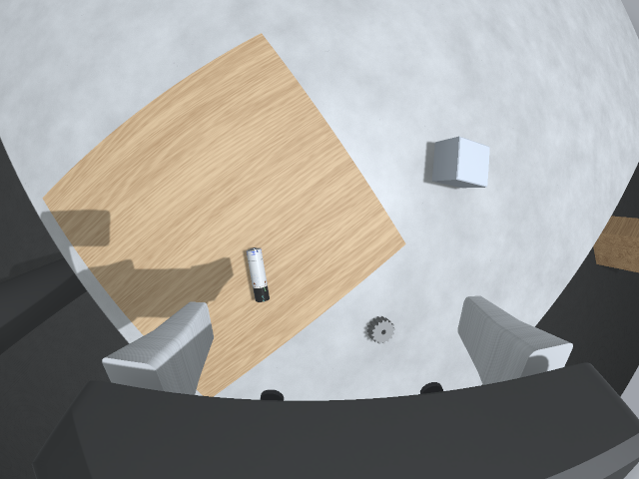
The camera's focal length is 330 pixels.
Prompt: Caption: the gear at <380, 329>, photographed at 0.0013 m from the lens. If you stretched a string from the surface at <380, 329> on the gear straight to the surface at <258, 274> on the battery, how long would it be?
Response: The distance is about 0.146 m.

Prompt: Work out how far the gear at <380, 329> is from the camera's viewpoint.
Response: I think there's been a mix-up: it looks like 0.341 m, not 0.0013 m.

